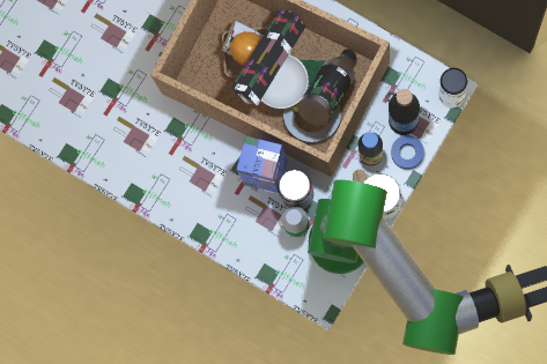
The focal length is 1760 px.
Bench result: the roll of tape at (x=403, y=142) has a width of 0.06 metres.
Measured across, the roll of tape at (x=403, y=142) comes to 0.06 metres.
